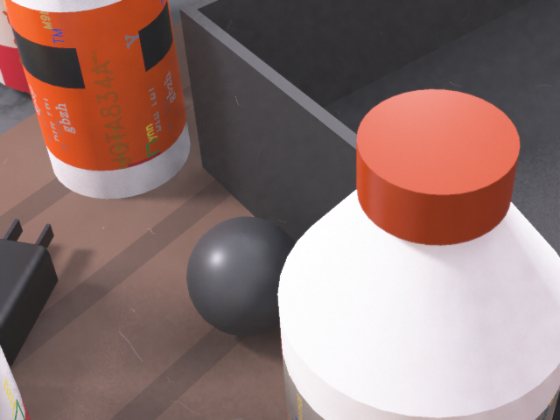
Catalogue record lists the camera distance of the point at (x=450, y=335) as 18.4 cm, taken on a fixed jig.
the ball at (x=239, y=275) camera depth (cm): 30.2
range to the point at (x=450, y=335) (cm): 18.4
